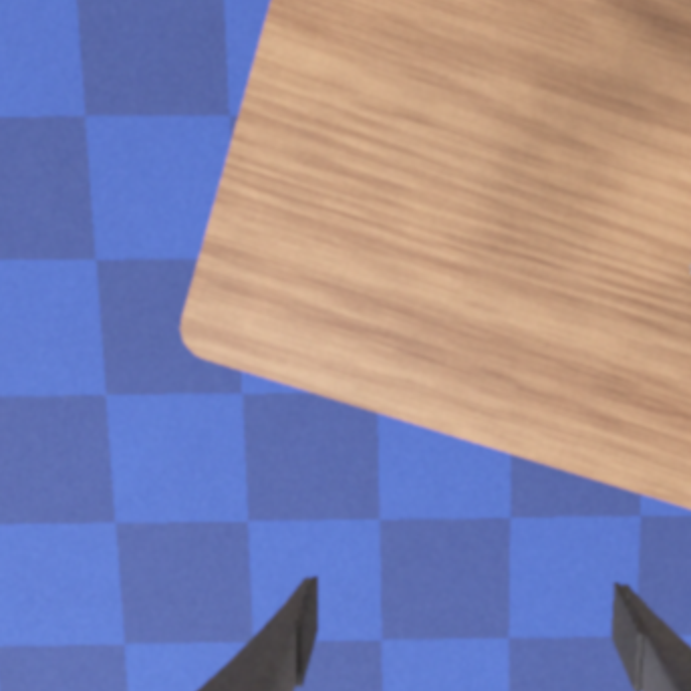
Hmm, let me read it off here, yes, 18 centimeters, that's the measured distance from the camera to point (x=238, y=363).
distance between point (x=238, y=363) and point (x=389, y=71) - 8.9 centimeters
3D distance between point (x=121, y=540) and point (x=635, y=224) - 17.1 centimeters
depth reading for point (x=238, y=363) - 18 centimeters
